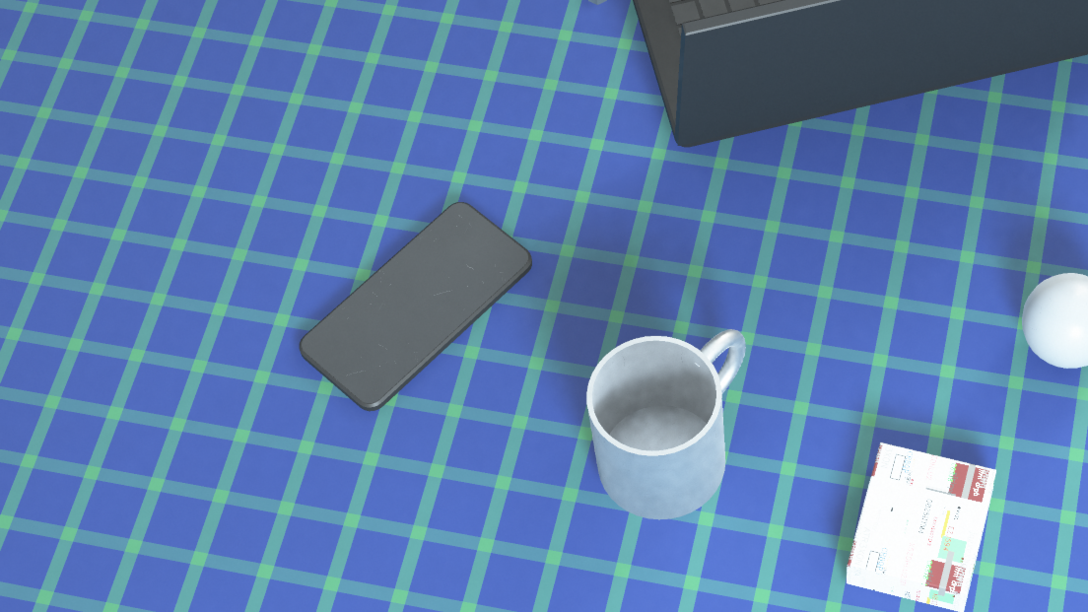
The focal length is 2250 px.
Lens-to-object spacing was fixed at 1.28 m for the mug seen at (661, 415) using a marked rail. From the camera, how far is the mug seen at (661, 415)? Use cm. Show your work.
Depth ≈ 128.0 cm (given)
There's nothing to calculate: the depth is 128.0 cm.
